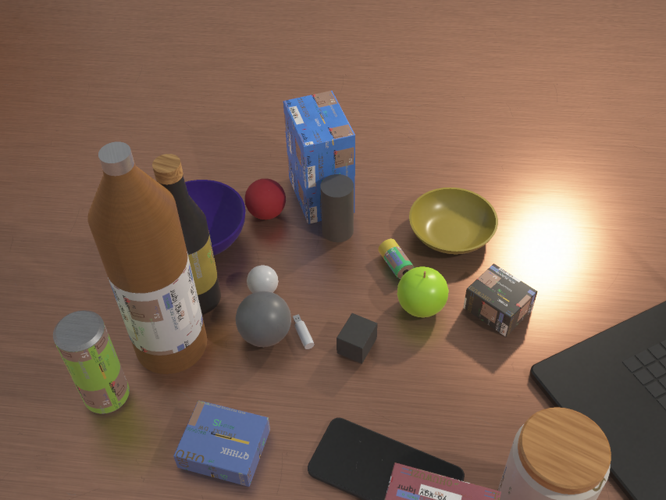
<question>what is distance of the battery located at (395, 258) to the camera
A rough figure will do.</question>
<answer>102 centimeters</answer>
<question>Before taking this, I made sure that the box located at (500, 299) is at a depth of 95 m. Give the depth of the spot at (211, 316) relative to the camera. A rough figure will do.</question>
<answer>99 centimeters</answer>
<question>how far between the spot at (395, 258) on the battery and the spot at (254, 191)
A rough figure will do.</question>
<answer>21 centimeters</answer>
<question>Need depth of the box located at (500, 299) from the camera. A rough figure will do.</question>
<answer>About 95 centimeters, going by the photo. Is 95 m a typo?</answer>
